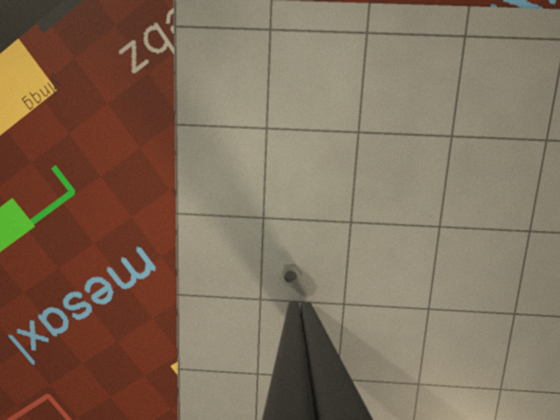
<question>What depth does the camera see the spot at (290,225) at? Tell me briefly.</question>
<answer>0.156m from the camera.</answer>
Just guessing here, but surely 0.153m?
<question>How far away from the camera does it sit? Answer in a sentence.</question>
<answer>The camera is 0.156m from the spot at (290,225).</answer>
